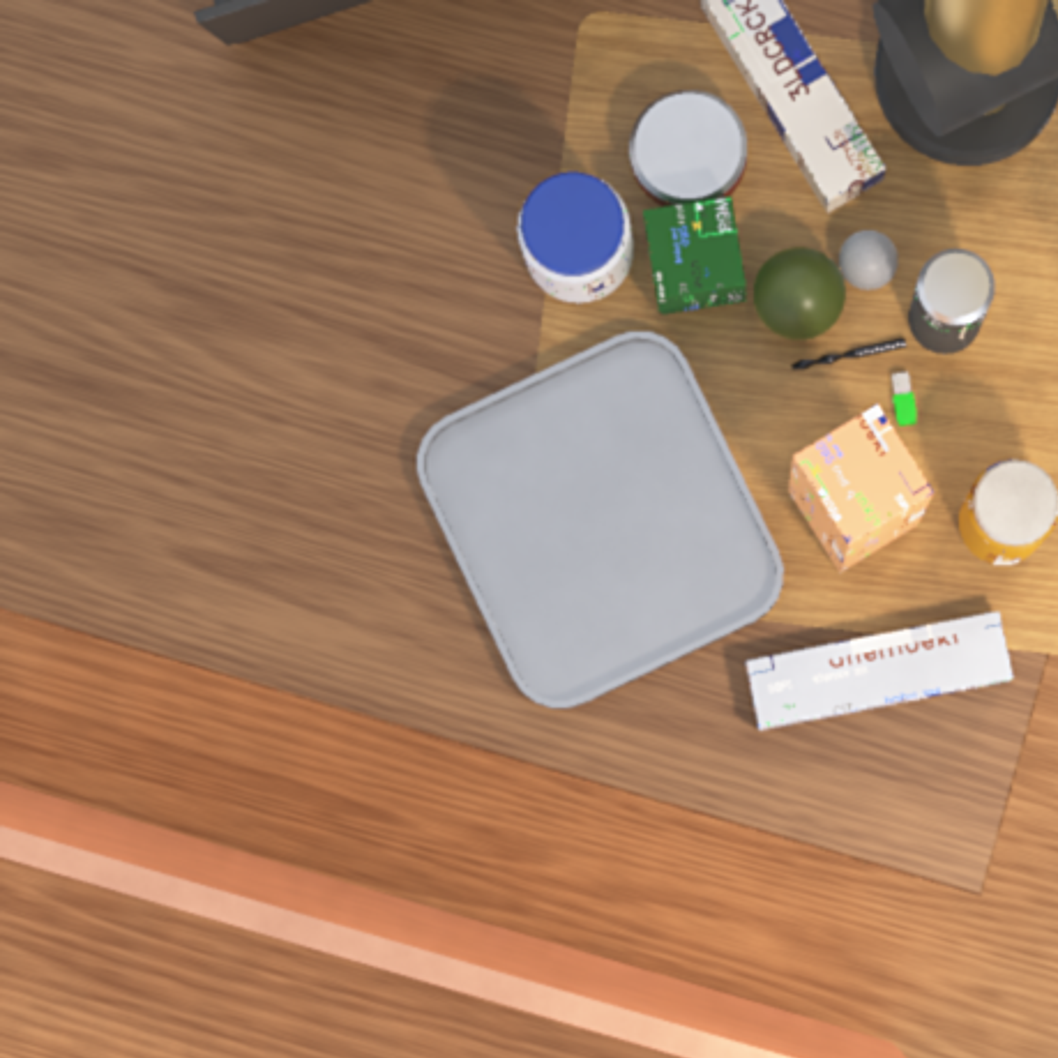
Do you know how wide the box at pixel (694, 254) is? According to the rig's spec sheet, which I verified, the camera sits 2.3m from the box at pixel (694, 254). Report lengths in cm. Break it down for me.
Depth: about 230.0 cm (as stated)
Endpoints: (650, 262), (739, 248)
Span in the image = sqrt((739 - 650)^2 + (262 - 248)^2) = 90 px
Focal length: about 3230 px
Actual span = depth * span in the image / focal length = 230.0 * 90 / 3230 = 6.4 cm
